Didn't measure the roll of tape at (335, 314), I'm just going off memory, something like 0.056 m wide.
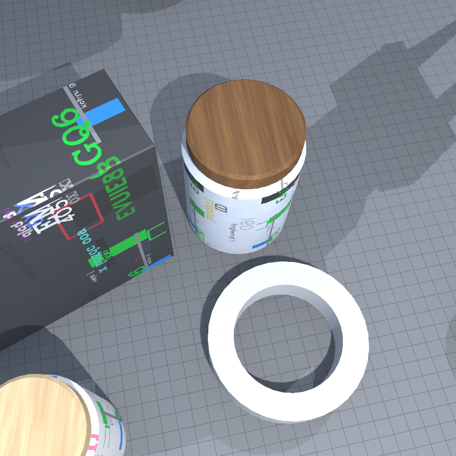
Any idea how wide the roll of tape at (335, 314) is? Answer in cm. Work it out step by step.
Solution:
Depth ≈ 35.2 cm
Edge pixels: (211, 364), (364, 318)
Span in pixels = √((364 - 211)² + (364 - 318)²) = 160 px
Focal length ≈ 510 px
Physical span = depth · span in pixels / focal length = 35.2 · 160 / 510 = 11.0 cm
